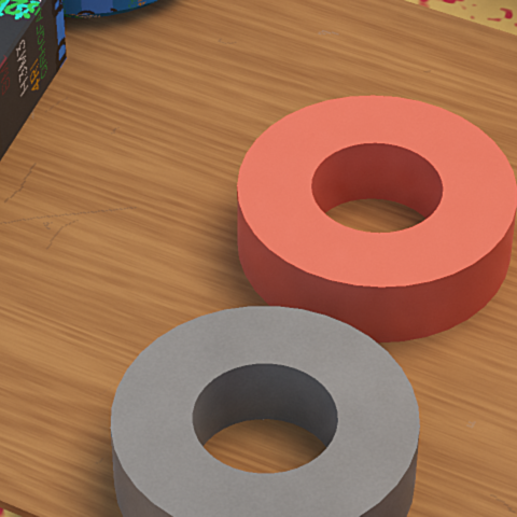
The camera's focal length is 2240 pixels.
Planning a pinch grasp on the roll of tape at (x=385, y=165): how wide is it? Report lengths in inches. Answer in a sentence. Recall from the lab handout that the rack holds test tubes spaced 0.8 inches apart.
The width of the roll of tape at (x=385, y=165) is 2.6 inches.

